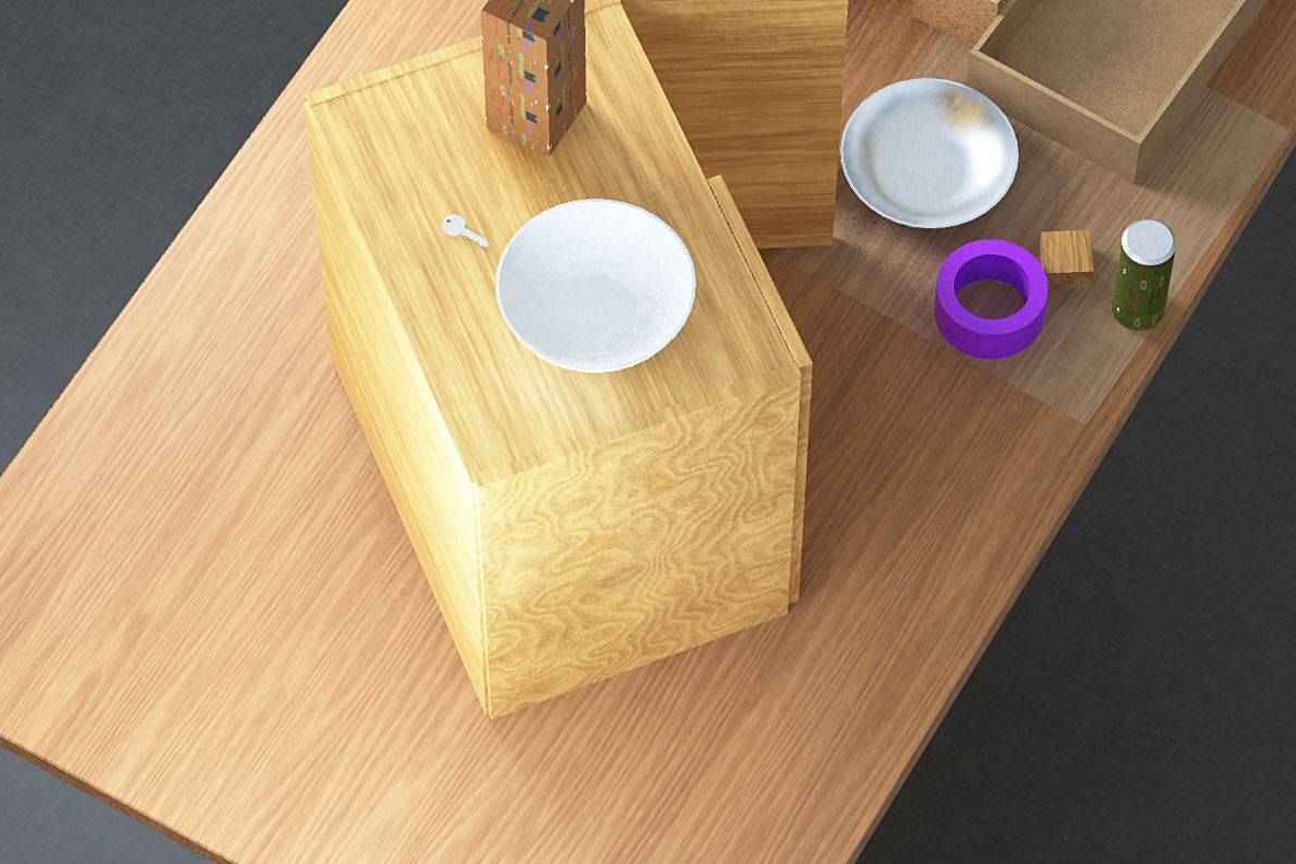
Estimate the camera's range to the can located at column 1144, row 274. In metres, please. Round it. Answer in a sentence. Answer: The depth of the can located at column 1144, row 274 is 4.9 metres.
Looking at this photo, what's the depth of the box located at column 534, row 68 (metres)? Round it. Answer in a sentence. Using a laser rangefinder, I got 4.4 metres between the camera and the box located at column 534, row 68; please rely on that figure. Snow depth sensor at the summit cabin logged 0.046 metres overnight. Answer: The camera is separated from the box located at column 534, row 68 by 4.4 metres.
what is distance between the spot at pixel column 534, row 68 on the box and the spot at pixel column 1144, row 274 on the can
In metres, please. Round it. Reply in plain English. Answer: Straight-line distance, the spot at pixel column 534, row 68 on the box to the spot at pixel column 1144, row 274 on the can: 0.8 metres.
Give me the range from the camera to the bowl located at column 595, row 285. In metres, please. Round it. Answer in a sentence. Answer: The bowl located at column 595, row 285 sits 4.4 metres from the camera.
